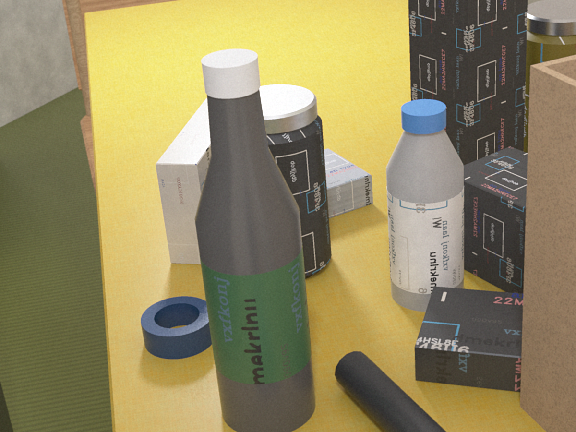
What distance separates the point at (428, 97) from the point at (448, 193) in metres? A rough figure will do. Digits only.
0.21
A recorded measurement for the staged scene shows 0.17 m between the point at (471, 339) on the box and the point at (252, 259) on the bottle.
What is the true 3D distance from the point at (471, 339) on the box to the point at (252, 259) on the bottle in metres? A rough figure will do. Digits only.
0.17
